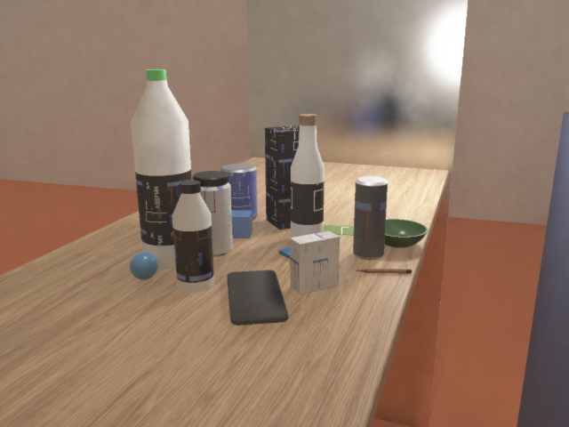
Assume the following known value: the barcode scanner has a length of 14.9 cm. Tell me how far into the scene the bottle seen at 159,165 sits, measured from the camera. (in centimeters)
81.2 cm
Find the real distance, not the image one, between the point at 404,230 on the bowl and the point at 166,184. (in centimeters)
45 cm
